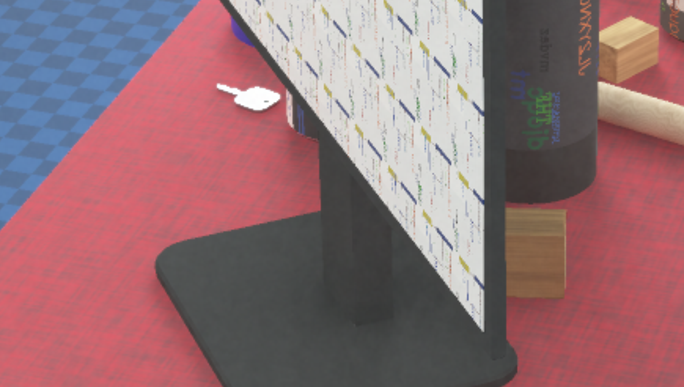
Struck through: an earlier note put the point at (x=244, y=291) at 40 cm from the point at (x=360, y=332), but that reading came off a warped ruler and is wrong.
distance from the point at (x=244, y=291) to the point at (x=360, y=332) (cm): 9
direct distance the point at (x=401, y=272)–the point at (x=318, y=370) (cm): 12
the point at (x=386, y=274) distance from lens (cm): 172
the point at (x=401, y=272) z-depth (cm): 178
